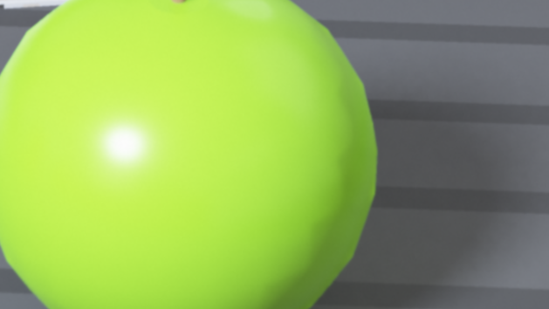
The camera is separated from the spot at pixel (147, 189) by 39.5cm.
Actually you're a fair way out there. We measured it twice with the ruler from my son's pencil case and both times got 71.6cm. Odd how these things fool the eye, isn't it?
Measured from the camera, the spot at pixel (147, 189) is 71.6cm away.
